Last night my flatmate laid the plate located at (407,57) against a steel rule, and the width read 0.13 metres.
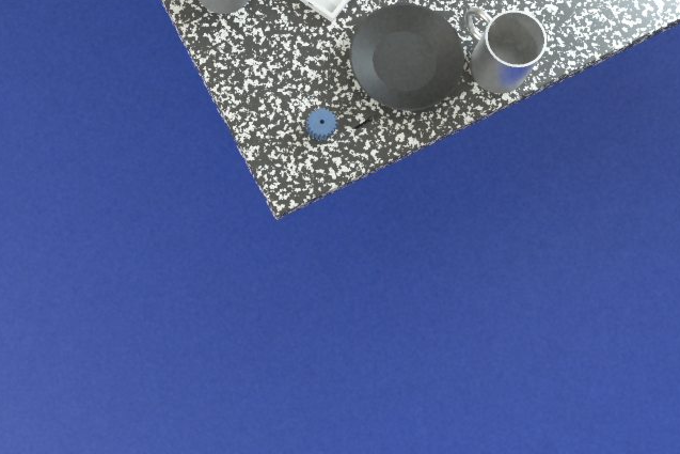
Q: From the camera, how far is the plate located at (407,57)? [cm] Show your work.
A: Real size = 13.0 cm (given)
Endpoints: (349, 57), (463, 57)
Size in the image = 463 - 349 = 114 px
Focal length ≈ 1270 px
Distance = focal length * real size / size in the image = 1270 * 13.0 / 114 = 144.8 cm
